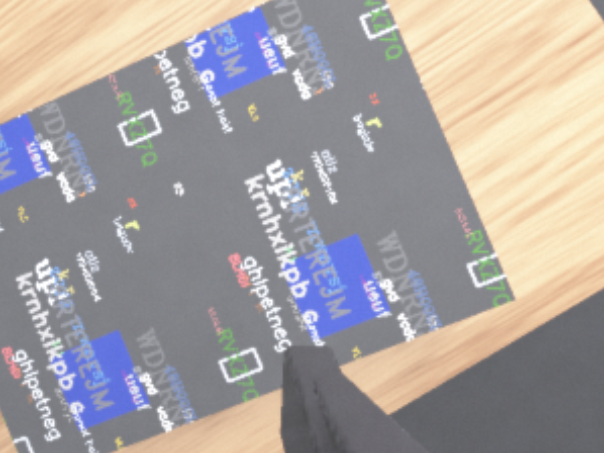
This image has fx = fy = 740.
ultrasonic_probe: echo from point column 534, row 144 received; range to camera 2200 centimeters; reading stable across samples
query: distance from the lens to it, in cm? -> I think there's been a mix-up: it looks like 37.4 centimeters, not 2200 centimeters.
